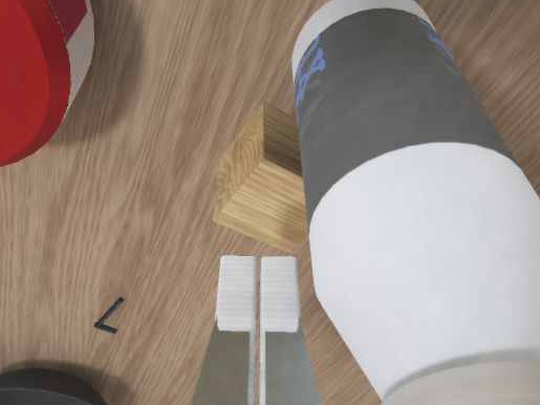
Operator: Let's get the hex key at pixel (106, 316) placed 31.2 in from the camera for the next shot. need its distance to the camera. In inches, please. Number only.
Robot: 10
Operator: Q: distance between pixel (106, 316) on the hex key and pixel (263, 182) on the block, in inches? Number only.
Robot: 6.1
